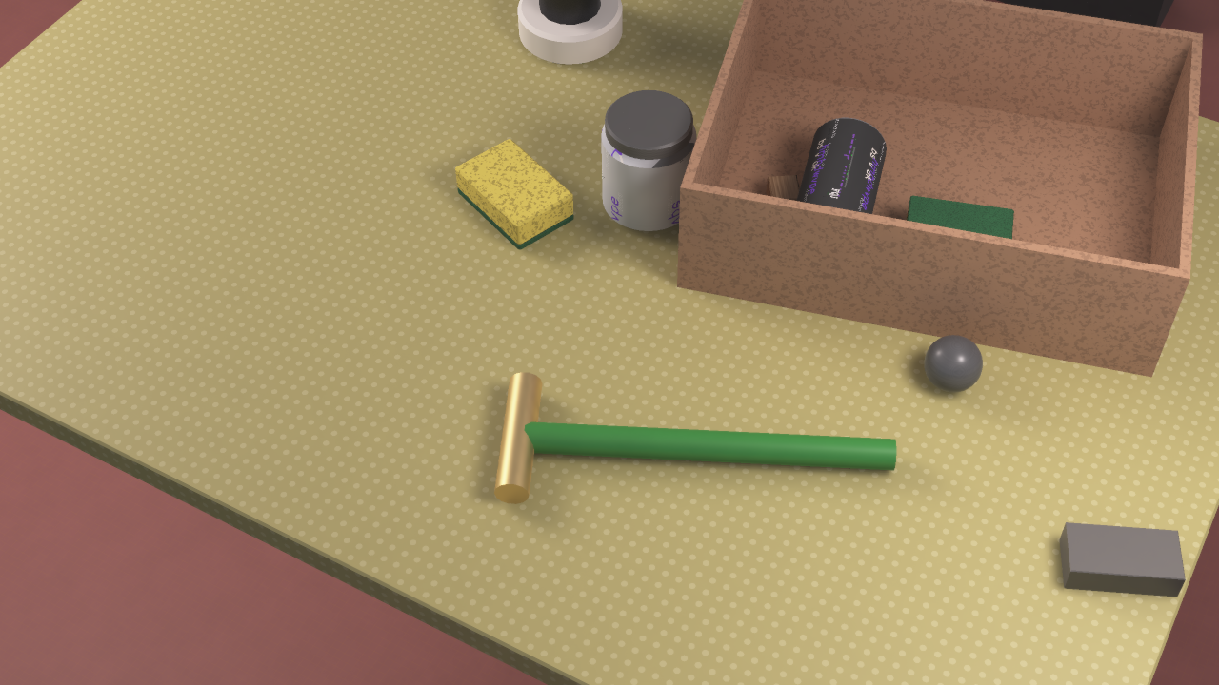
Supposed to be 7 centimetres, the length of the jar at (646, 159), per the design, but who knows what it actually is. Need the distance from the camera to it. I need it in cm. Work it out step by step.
True size: about 12.1 cm
Edges: (629, 227), (658, 91)
Apparent size = sqrt((658 - 629)^2 + (227 - 91)^2) = 139 px
Focal length: about 1630 px
Depth = focal length * true size / apparent size = 1630 * 12.1 / 139 = 141.9 cm
